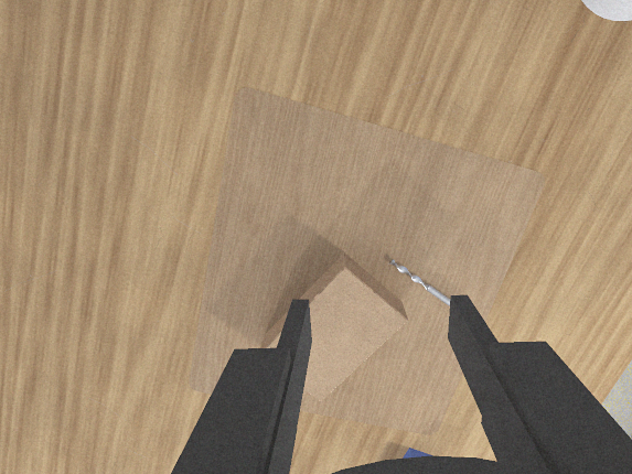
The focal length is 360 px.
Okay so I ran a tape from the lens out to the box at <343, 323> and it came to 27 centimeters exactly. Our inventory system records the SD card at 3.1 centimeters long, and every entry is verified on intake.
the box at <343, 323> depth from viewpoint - 27 centimeters
